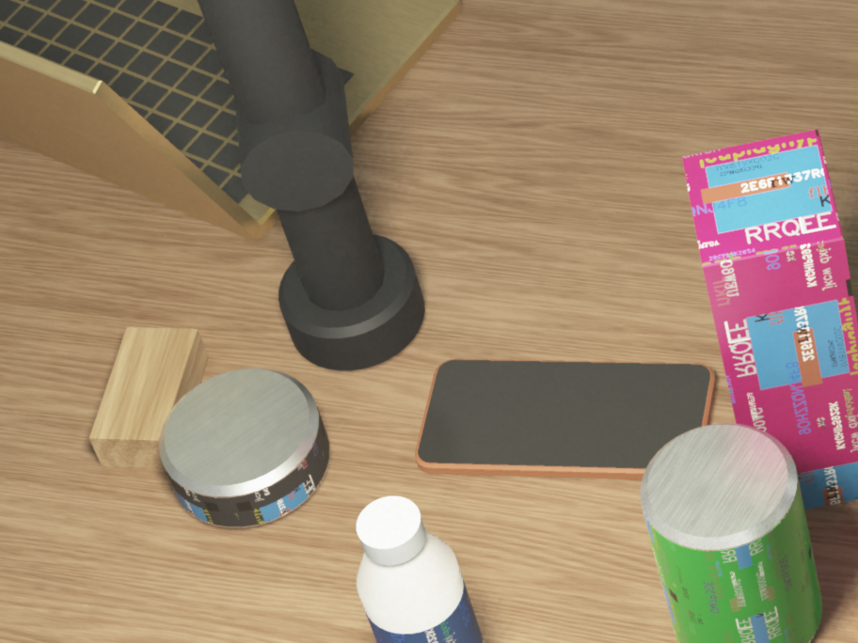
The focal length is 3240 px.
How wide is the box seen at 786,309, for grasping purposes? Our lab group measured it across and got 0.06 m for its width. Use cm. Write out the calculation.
Actual size ~ 6.0 cm (from the question)
No estimate is needed, so the answer is 6.0 cm.
